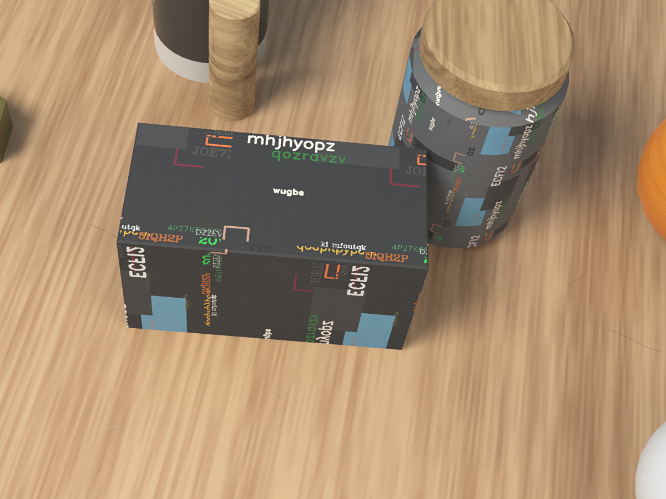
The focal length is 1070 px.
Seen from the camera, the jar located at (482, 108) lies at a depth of 42.7 cm.
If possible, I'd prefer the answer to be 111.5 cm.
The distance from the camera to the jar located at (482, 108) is 42.7 cm.
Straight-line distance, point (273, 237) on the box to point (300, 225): 1.2 cm.
